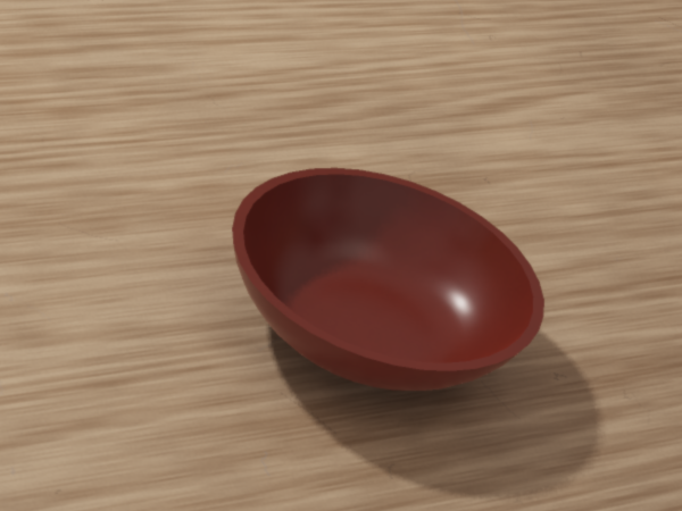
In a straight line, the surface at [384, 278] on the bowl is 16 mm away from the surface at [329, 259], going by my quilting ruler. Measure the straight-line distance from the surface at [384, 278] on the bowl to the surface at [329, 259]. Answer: 16 mm
